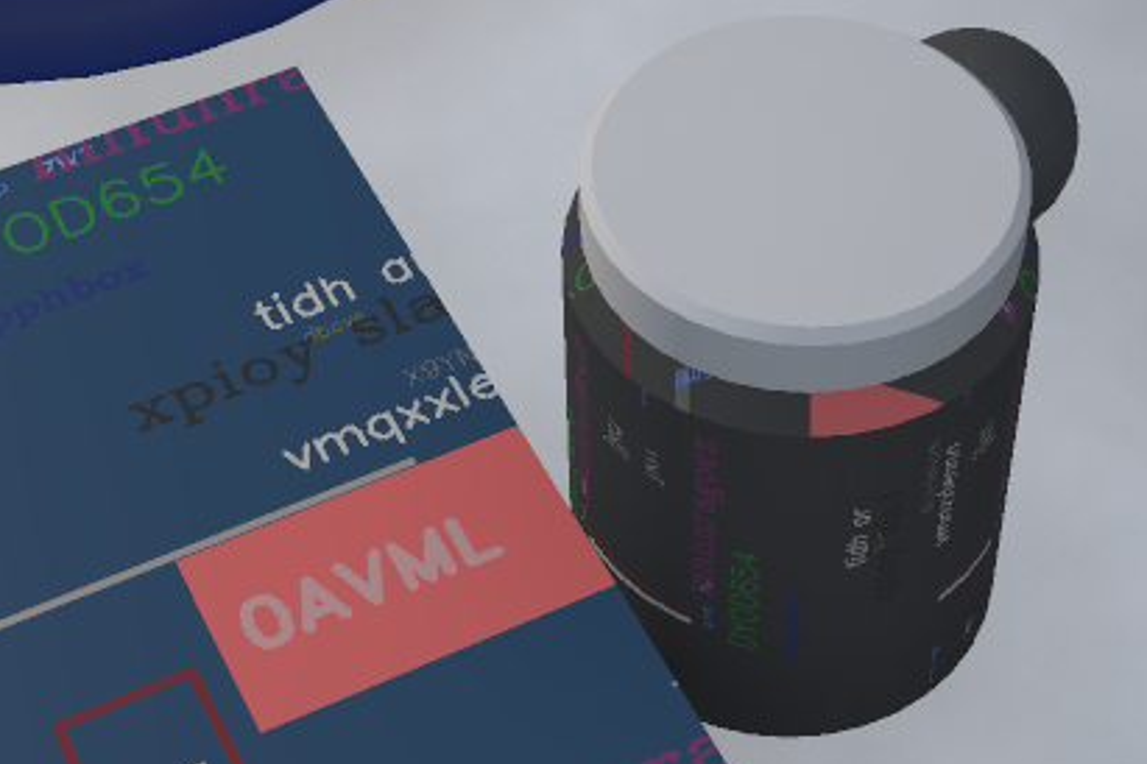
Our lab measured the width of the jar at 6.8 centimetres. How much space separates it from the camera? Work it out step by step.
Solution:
True size = 6.8 cm (from the question)
Opposite edges: (564, 341), (1016, 410)
Size in the image = sqrt((1016 - 564)^2 + (410 - 341)^2) = 457 px
Focal length ≈ 2920 px
Distance from the camera = focal length * true size / size in the image = 2920 * 6.8 / 457 = 43.4 cm
